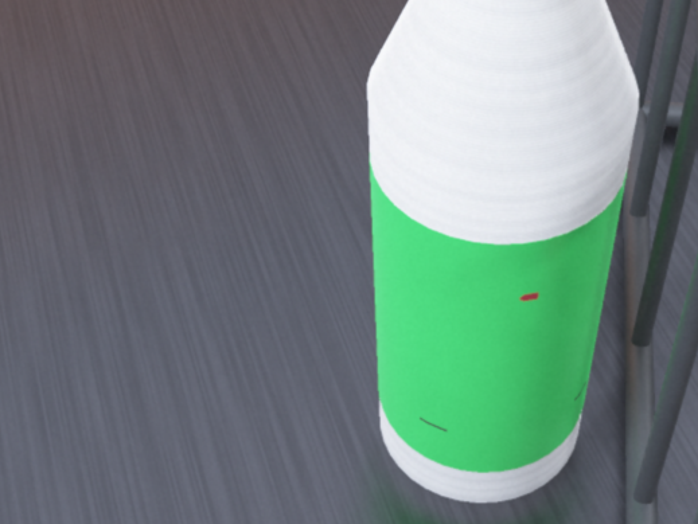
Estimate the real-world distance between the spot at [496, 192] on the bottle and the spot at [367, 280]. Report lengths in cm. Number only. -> 14.4
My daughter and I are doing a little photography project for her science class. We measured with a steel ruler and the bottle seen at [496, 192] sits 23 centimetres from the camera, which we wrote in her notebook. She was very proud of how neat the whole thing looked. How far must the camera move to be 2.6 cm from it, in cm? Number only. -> 20.4
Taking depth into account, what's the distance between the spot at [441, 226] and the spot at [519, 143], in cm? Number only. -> 2.6
